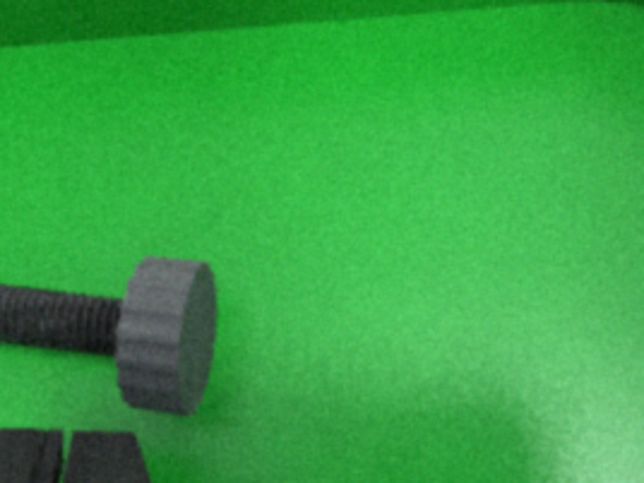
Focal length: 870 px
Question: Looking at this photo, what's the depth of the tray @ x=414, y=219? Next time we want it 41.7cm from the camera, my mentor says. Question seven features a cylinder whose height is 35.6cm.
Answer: 12.1cm.

